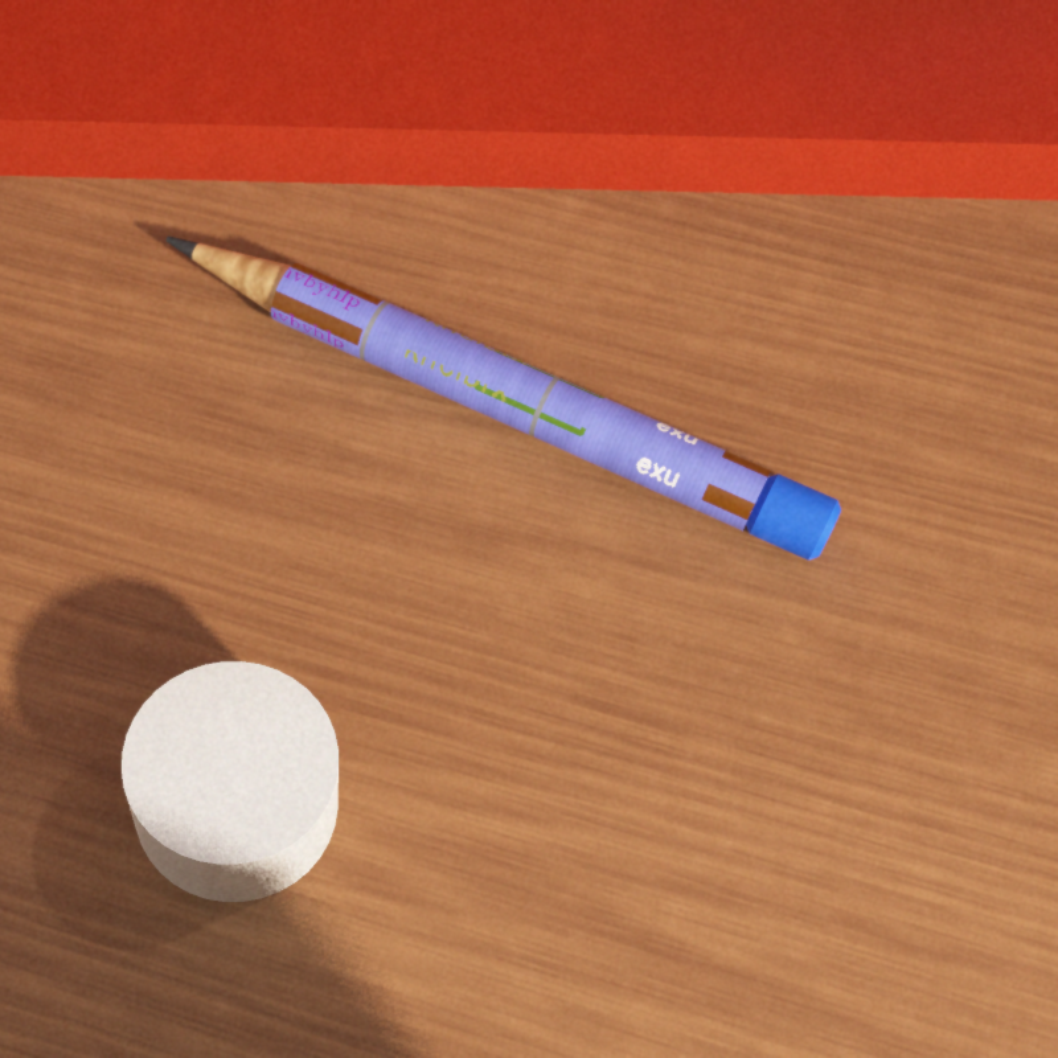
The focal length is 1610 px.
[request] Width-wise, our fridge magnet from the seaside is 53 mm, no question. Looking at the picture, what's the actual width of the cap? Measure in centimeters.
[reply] Measured across, the cap comes to 2.4 centimetres.
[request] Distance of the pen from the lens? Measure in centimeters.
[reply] Relative to the camera, the pen sits at a depth of 21.7 centimetres.
